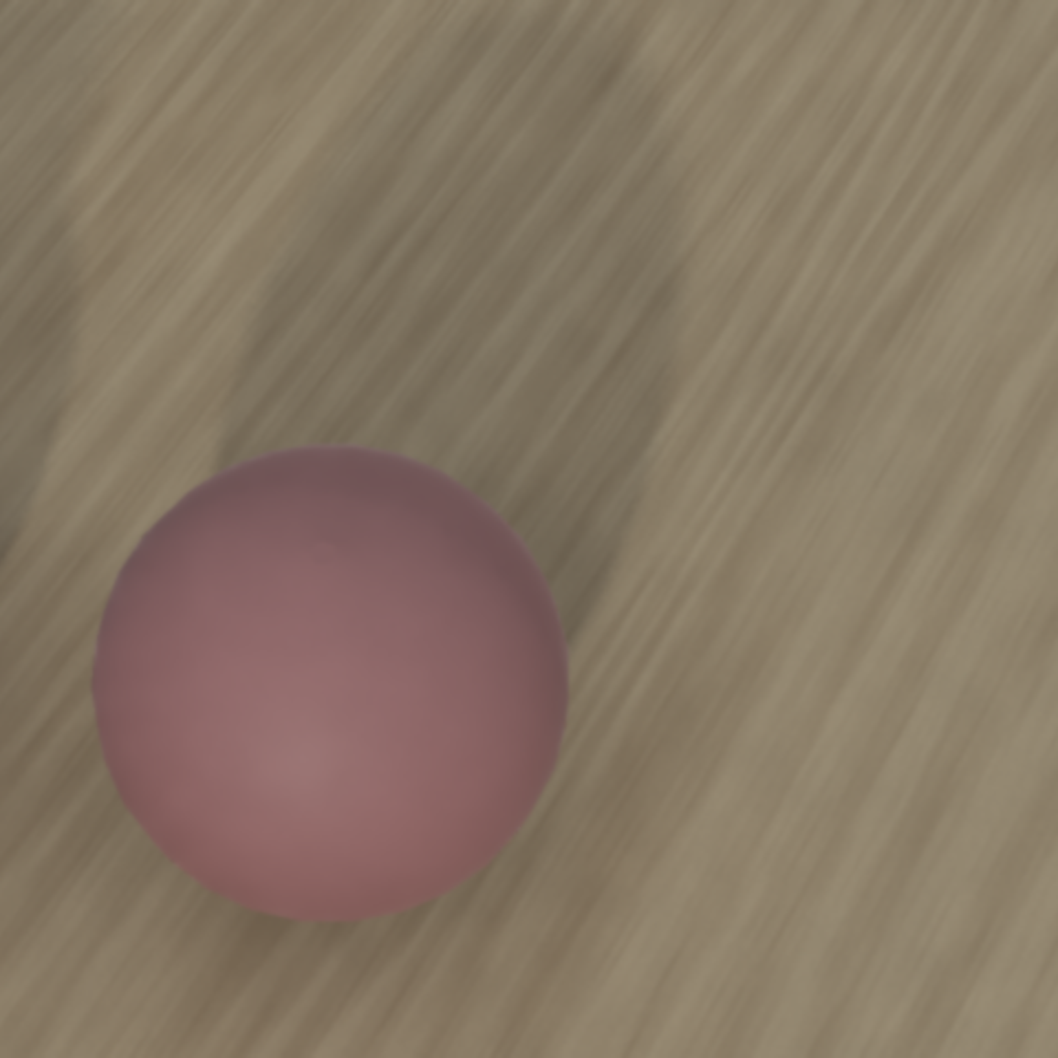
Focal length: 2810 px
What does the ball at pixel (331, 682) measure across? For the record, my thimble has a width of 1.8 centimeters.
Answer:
about 5.5 centimeters
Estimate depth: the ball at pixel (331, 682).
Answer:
about 30.7 centimeters
